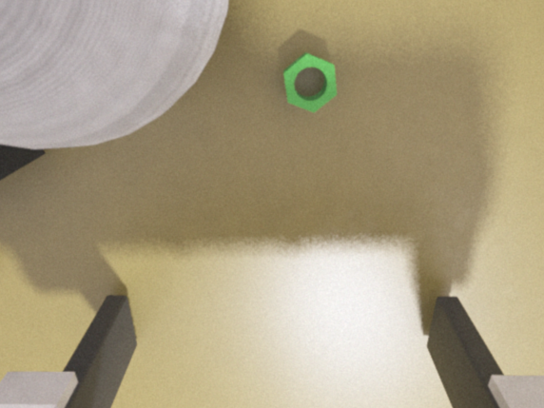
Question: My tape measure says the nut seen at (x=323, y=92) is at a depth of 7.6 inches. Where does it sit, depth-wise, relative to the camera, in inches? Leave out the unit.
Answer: 7.6

